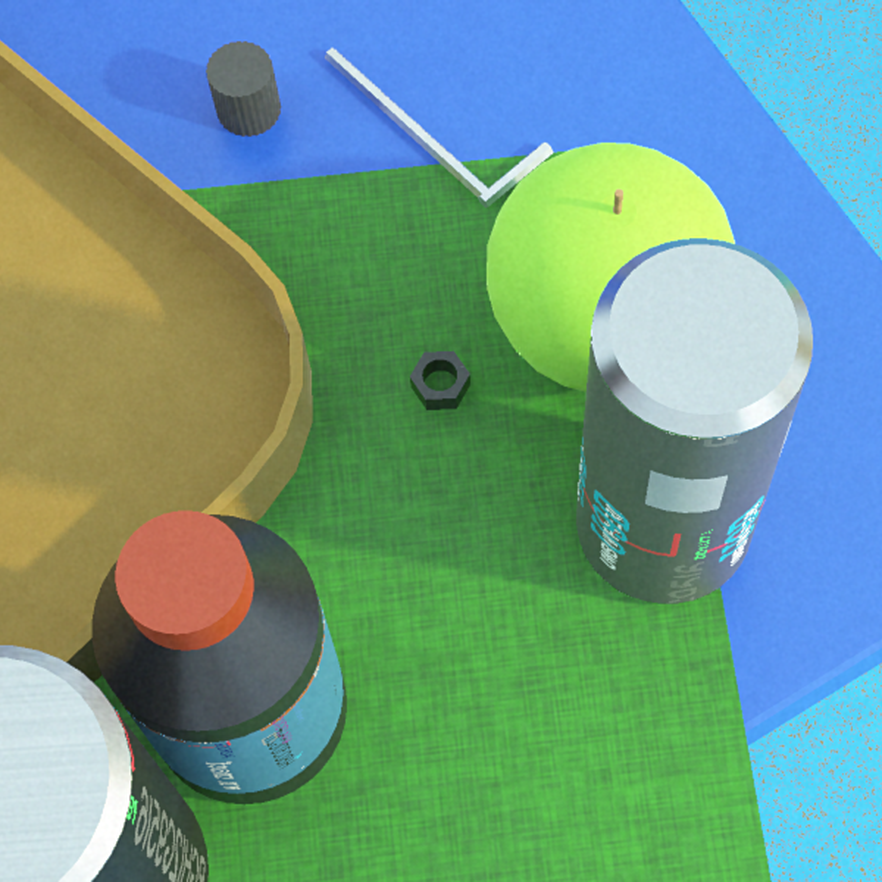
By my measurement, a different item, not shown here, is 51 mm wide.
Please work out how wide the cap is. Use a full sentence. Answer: Edge to edge, the cap spans 21 mm.
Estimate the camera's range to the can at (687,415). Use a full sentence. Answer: The depth at the can at (687,415) is 436 mm.
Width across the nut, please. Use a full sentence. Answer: The true width of the nut is 18 mm.
